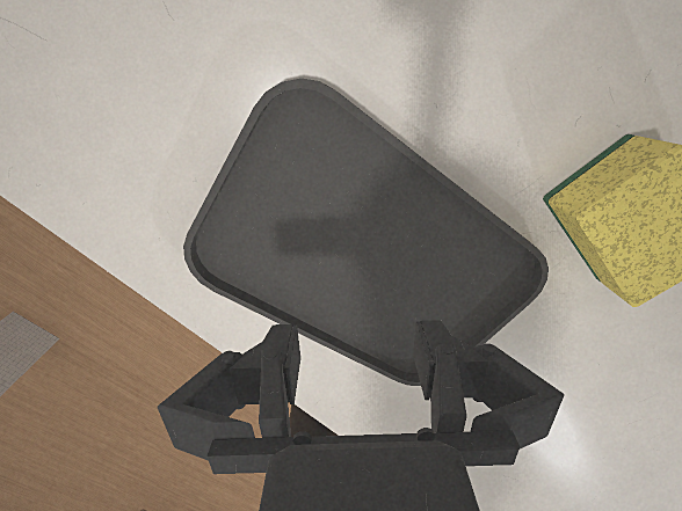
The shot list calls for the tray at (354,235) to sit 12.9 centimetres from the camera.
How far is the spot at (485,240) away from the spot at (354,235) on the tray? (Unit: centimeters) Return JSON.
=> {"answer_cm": 9.7}
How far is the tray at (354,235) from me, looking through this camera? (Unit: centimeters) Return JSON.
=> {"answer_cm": 24.4}
